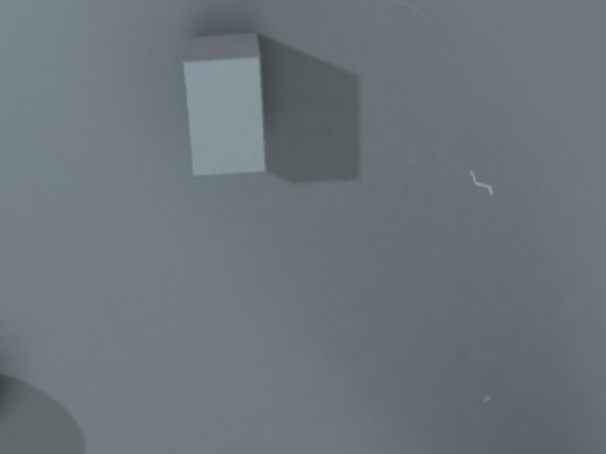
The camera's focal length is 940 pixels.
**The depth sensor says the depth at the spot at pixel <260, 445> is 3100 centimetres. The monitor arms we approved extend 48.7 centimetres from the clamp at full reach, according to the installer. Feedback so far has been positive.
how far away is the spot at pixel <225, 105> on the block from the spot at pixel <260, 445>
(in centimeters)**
~17.7 centimetres.

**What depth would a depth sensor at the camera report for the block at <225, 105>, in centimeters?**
~32.4 centimetres.

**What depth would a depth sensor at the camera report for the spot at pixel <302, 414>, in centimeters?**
~42.5 centimetres.

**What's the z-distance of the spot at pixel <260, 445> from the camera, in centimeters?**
I think there's been a mix-up: it looks like 43 centimetres, not 3100 centimetres.

